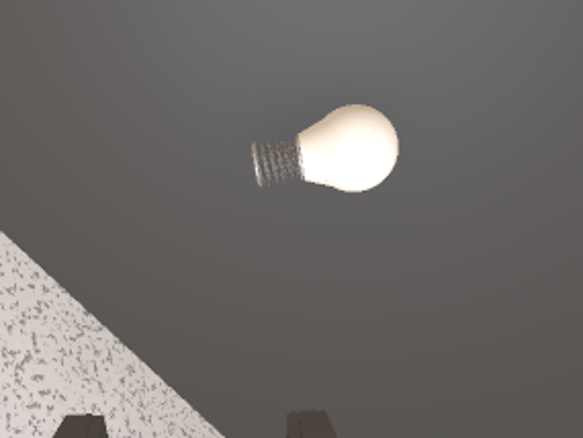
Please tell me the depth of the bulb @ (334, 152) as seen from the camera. ~6.9 inches
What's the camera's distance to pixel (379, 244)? ~8.7 inches
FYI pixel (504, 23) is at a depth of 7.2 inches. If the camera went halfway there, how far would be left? 3.6 inches
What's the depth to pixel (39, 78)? ~7.1 inches
